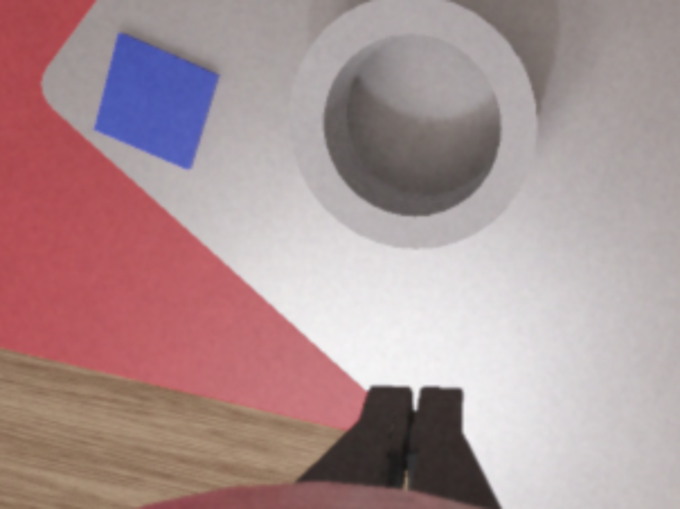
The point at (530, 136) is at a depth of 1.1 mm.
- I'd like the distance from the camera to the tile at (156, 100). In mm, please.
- 401 mm
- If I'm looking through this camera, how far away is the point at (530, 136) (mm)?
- It looks closer to 322 mm, so I'd double-check that 1.1 mm.
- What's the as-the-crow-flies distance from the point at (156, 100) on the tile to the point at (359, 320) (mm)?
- 147 mm
